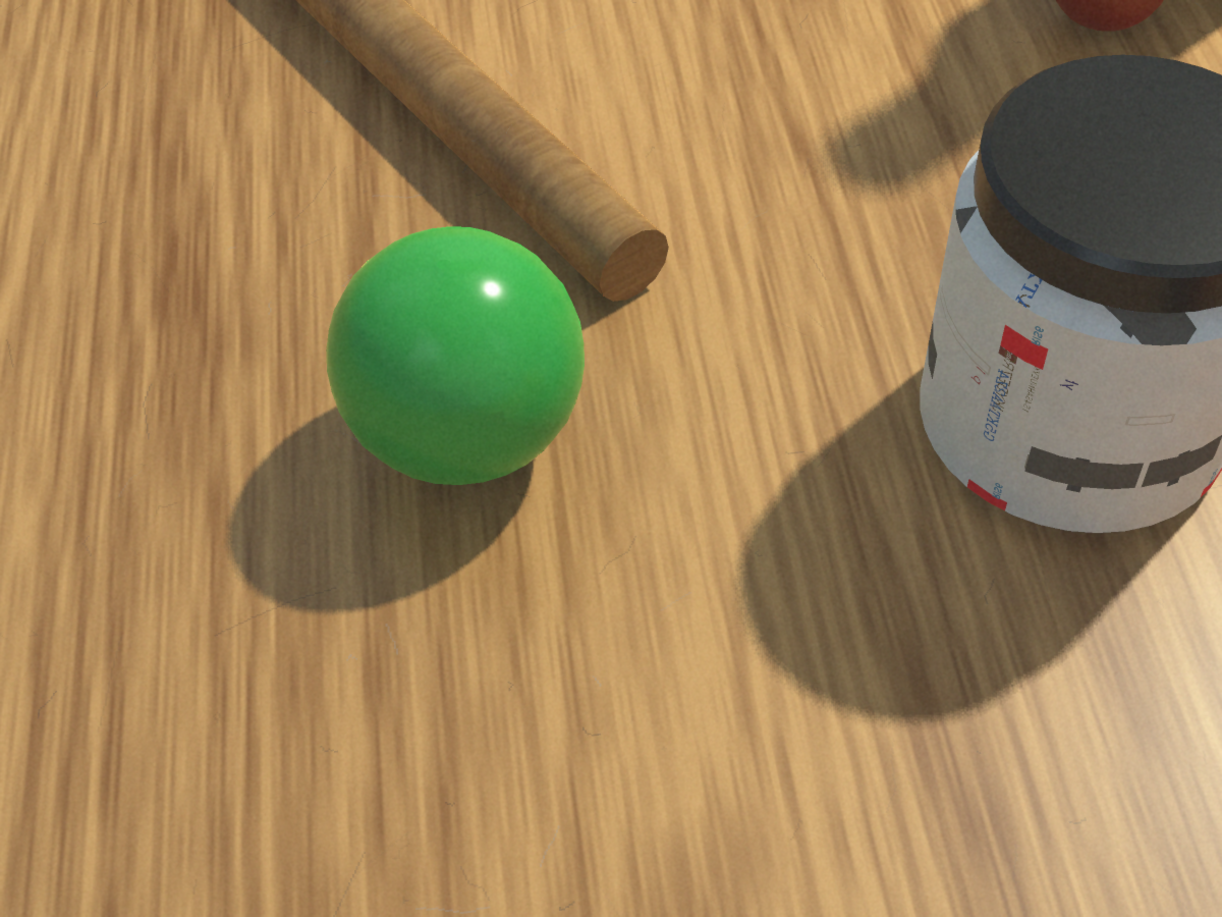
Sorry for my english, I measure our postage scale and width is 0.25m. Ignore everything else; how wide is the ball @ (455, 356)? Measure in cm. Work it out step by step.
Depth: about 42.8 cm
Endpoints: (353, 432), (557, 279)
Size in the image = sqrt((557 - 353)^2 + (432 - 279)^2) = 255 px
Focal length: about 1700 px
True size = depth * size in the image / focal length = 42.8 * 255 / 1700 = 6.4 cm
